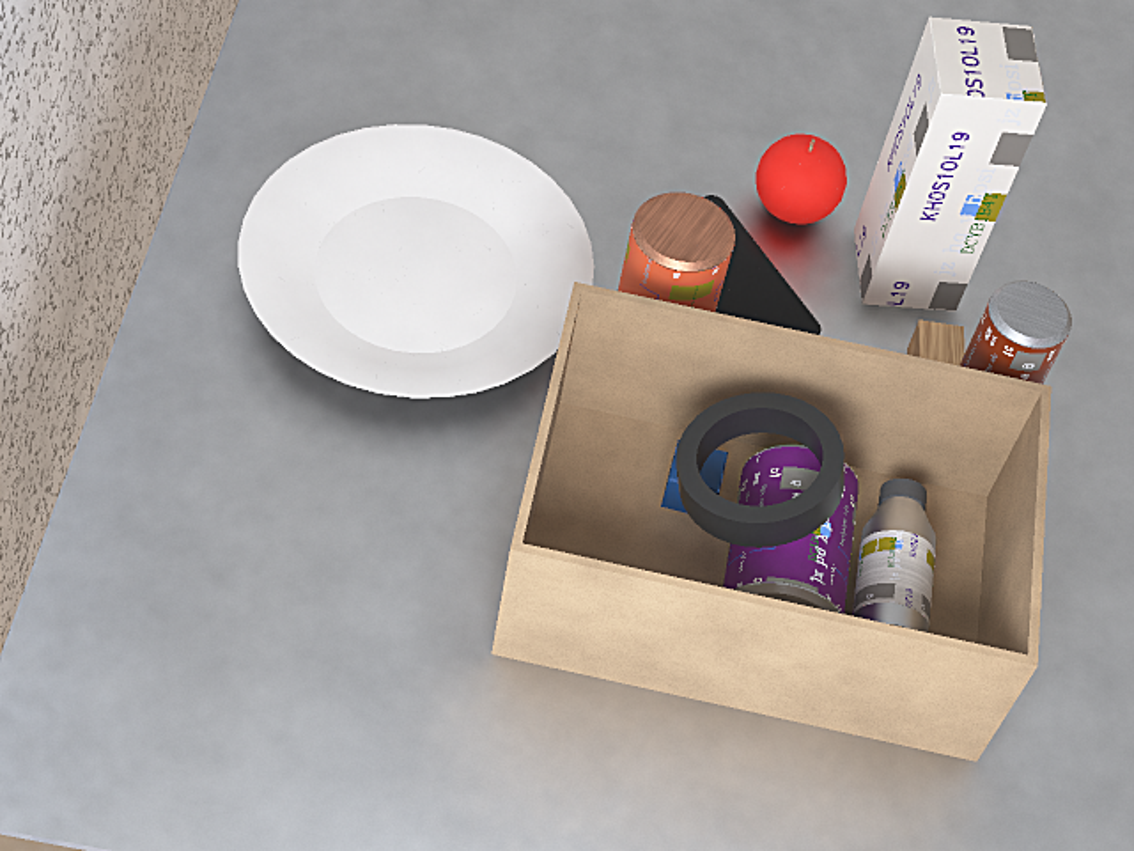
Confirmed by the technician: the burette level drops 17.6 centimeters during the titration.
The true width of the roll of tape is 10 centimeters.
